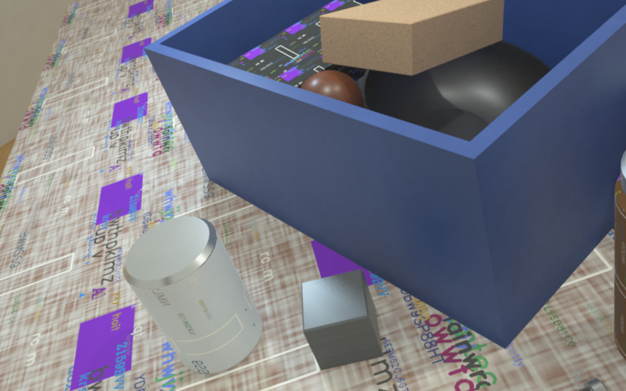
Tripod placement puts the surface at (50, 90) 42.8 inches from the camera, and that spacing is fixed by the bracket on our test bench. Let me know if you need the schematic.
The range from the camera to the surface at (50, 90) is 42.8 inches.
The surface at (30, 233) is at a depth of 29.3 inches.
